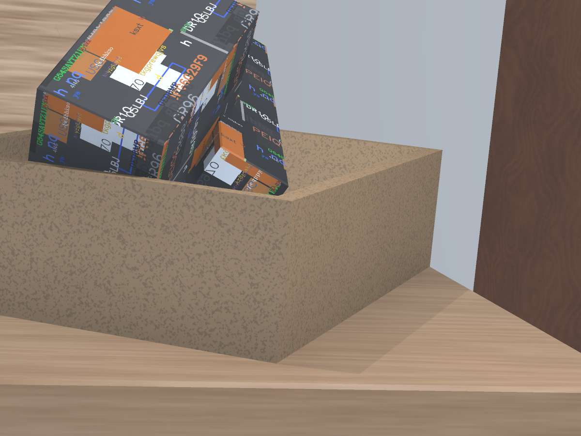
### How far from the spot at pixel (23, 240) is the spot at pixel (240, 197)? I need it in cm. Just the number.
11.3

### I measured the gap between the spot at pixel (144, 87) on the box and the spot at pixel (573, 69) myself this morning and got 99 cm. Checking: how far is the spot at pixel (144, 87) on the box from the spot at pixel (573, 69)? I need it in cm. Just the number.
99

